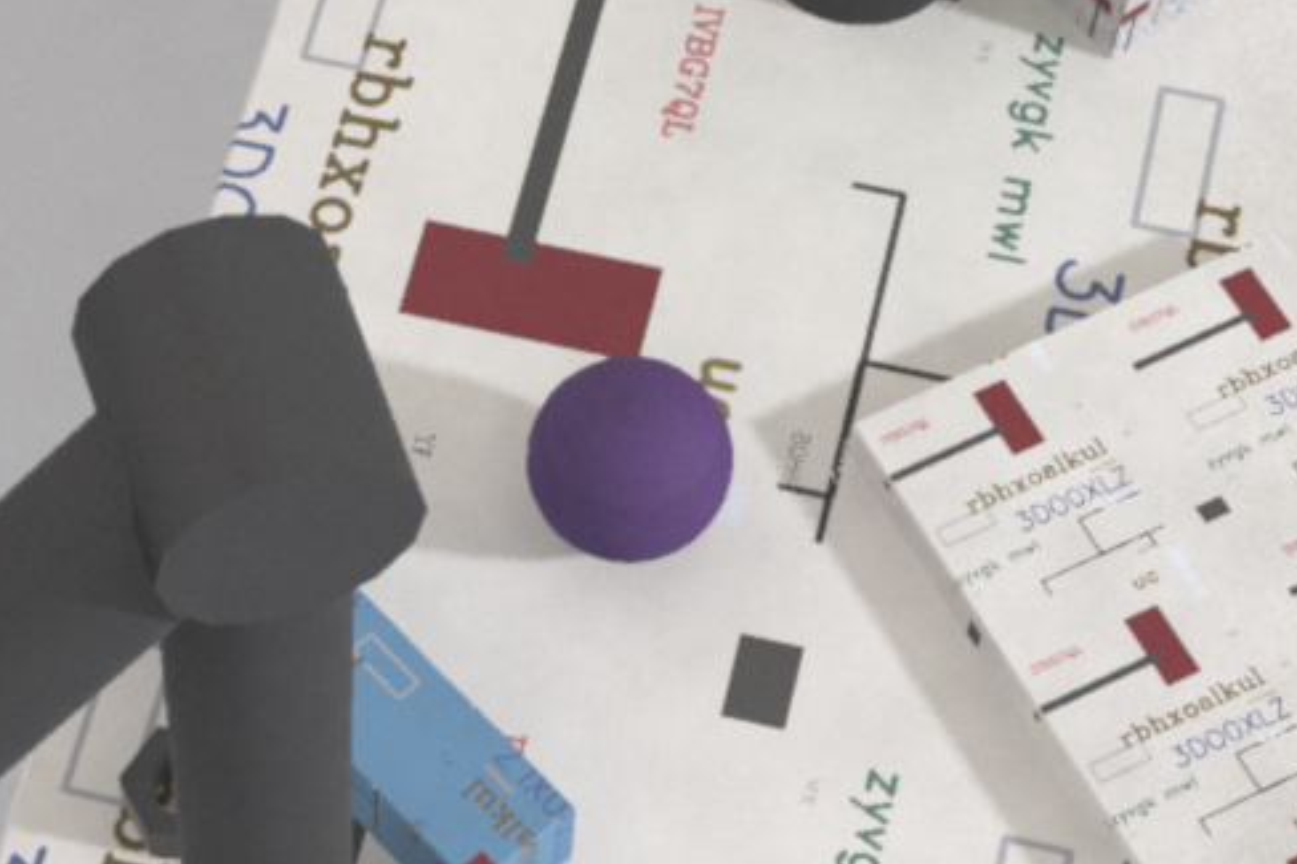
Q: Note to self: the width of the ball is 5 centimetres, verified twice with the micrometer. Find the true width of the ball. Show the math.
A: Real size = 5.0 cm (your figure)
Answer: 5.0 cm
